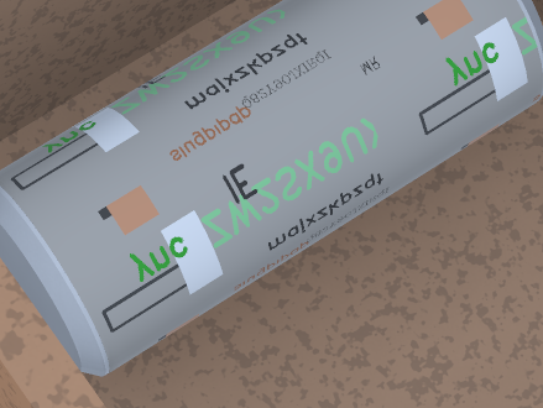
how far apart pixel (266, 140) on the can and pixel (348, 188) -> 2.5 centimetres.
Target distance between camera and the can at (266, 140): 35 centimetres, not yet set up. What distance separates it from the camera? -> 52 centimetres.
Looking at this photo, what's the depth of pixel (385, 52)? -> 52.9 centimetres.
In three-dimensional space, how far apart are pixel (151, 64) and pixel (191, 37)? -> 1.3 centimetres.
